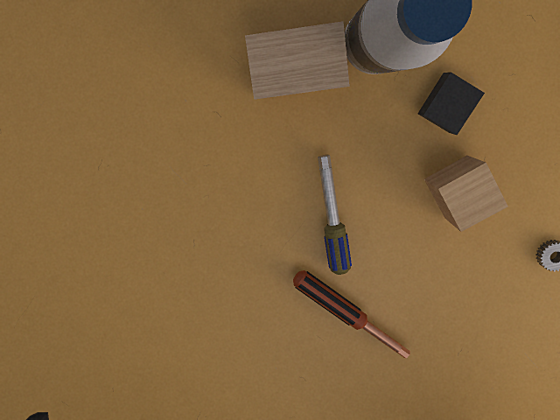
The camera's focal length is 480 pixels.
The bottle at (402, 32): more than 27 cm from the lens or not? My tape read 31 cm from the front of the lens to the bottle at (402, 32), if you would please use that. yes
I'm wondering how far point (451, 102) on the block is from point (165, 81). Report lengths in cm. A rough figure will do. I get 29 cm.
